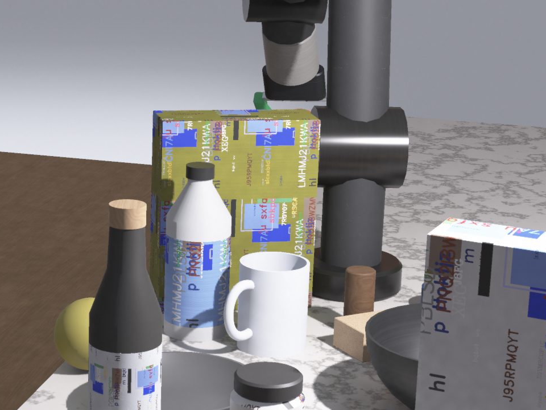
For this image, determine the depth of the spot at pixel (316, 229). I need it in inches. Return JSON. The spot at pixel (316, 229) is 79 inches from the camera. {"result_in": 79}
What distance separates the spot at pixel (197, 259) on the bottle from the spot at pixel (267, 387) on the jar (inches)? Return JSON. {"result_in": 15.4}
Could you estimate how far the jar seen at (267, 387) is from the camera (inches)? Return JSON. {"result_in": 45.8}
